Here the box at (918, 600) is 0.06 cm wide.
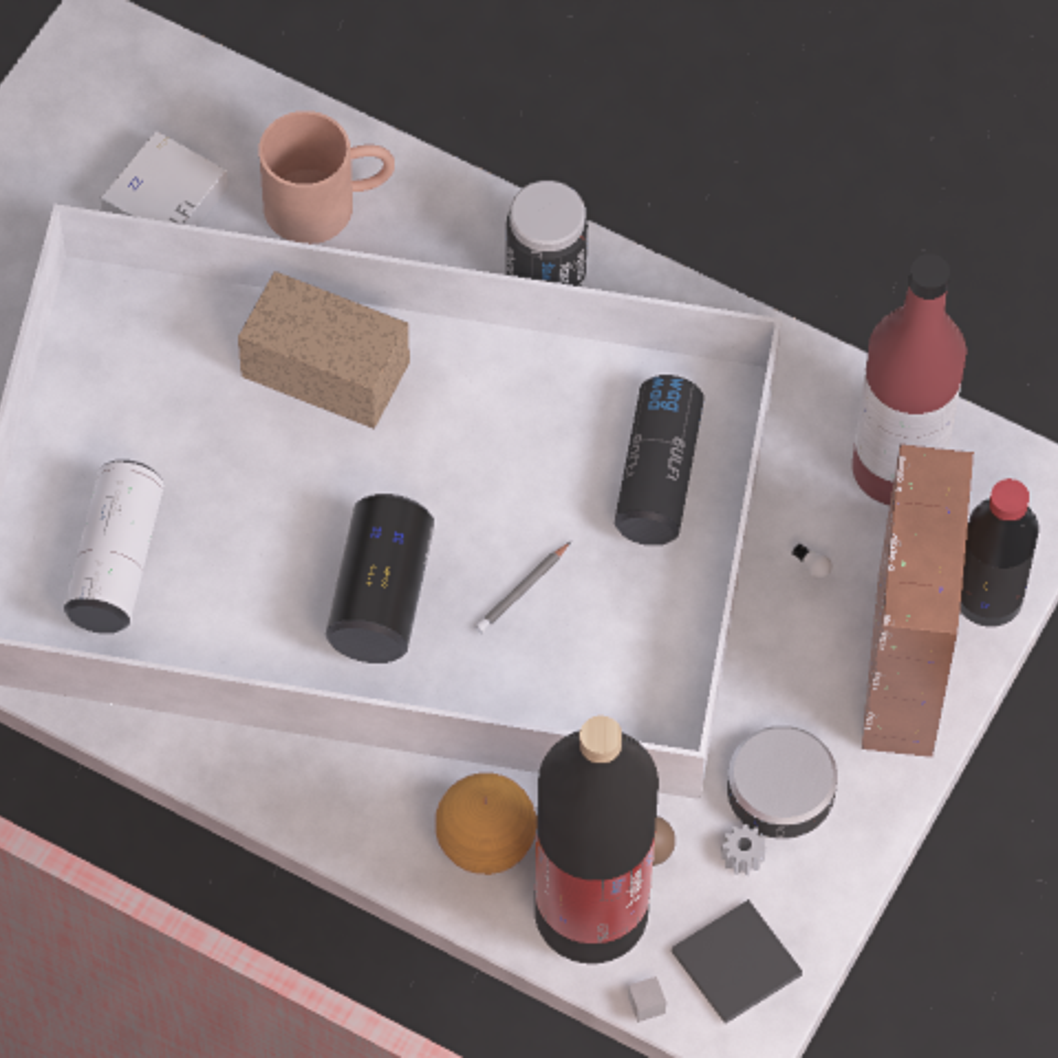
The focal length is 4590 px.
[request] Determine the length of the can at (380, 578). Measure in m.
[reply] about 0.13 m
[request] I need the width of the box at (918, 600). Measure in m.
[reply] About 0.06 m, going by the photo. Is 0.06 cm a typo?
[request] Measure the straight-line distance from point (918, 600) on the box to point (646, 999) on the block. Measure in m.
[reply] about 0.37 m
